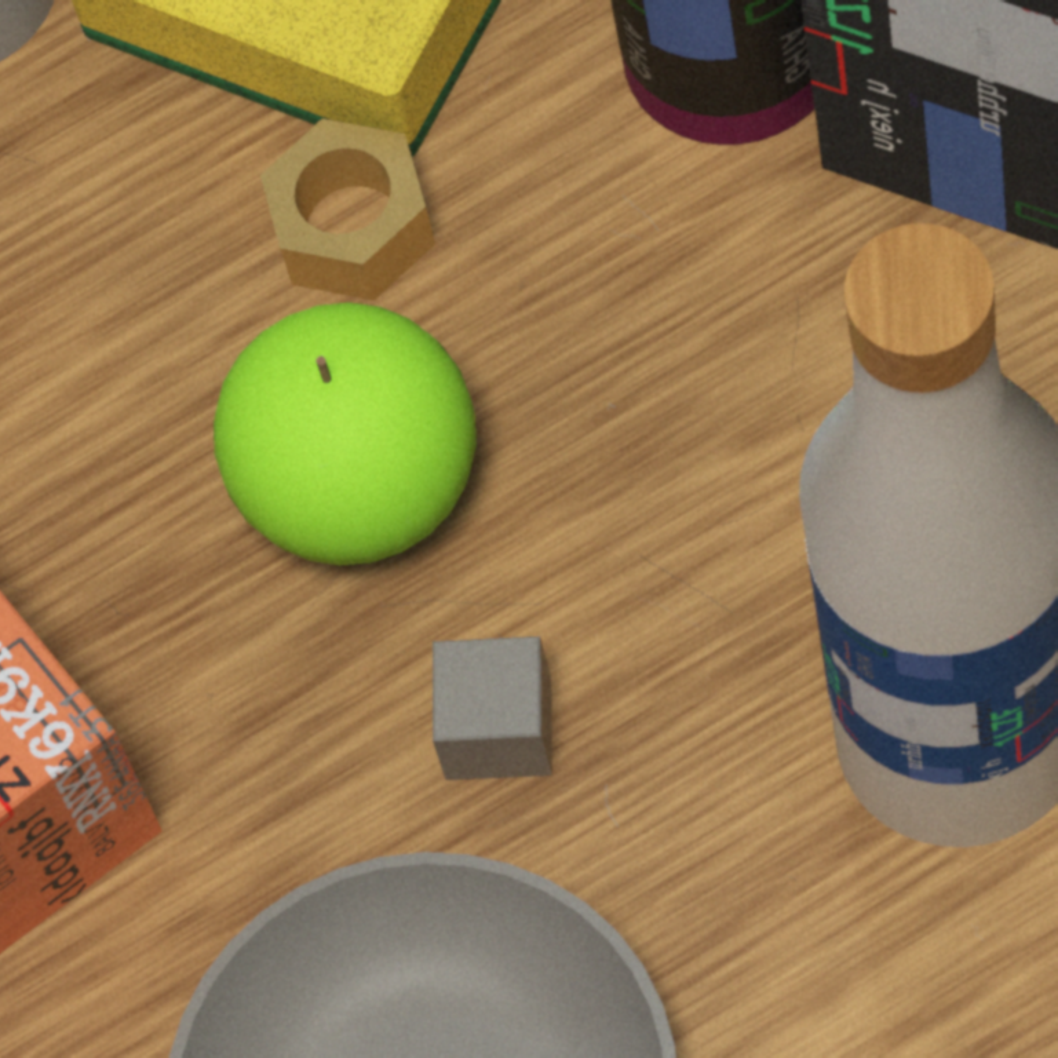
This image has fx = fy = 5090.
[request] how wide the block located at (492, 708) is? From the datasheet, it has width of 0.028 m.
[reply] 0.028 m
